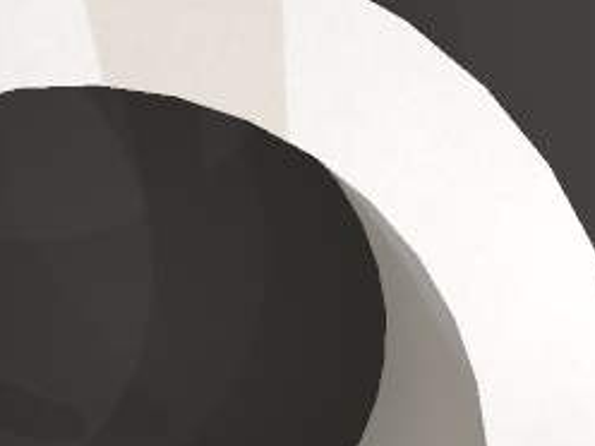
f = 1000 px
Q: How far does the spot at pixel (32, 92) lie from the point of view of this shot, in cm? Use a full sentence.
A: The range from the camera to the spot at pixel (32, 92) is 13.1 cm.
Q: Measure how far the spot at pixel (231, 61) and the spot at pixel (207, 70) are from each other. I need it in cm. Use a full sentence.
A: From the spot at pixel (231, 61) to the spot at pixel (207, 70) it is 0.2 cm.
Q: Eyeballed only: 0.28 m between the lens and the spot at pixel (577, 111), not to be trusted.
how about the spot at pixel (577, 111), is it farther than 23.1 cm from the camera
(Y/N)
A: N.
